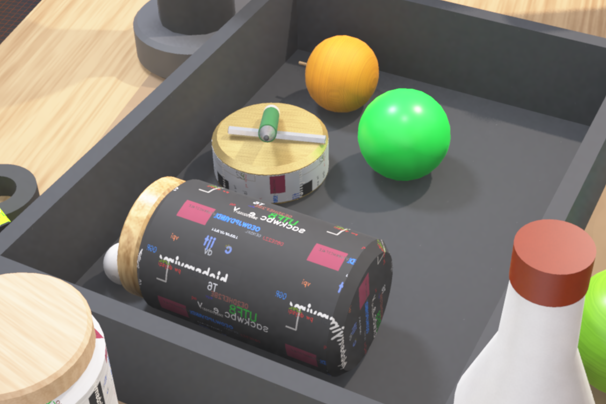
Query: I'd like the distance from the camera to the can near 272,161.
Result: 29.3 inches
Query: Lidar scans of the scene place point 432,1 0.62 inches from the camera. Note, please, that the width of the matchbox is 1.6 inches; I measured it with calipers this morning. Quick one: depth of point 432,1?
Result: 0.62 inches can't be right. It looks like about 32.8 inches.
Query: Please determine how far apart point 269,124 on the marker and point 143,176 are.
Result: 4.5 inches
